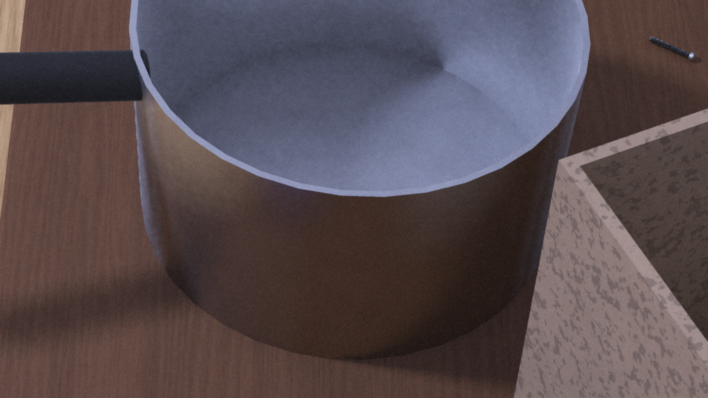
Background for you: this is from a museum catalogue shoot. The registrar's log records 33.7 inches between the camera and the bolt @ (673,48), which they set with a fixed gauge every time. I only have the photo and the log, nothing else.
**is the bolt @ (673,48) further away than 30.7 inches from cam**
Yep

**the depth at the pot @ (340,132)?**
32.2 inches

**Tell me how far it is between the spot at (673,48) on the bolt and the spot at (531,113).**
3.2 inches

